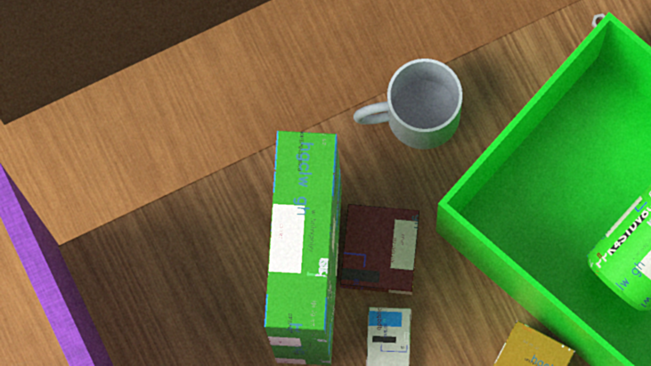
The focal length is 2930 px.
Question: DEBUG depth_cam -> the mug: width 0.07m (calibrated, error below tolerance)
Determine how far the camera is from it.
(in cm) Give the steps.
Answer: Real size ≈ 7.0 cm (from the question)
Edges: (394, 133), (454, 73)
Apparent size = √((454 − 394)² + (133 − 73)²) = 85 px
Distance = focal length × real size ÷ apparent size = 2930 × 7.0 ÷ 85 = 241.3 cm
